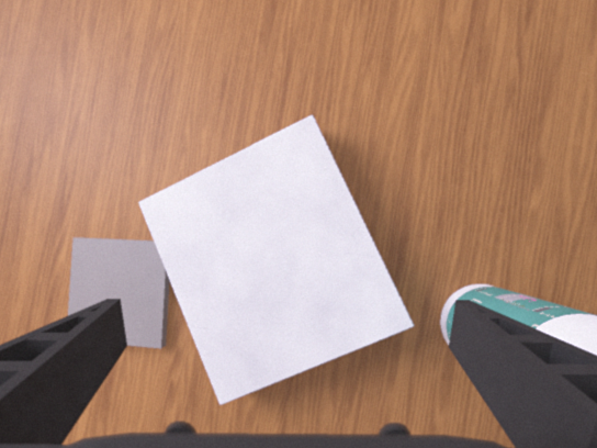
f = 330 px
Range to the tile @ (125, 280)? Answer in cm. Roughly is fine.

33 centimetres

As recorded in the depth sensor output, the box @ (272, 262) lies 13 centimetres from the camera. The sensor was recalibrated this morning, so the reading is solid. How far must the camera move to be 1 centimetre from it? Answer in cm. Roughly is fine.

12 centimetres

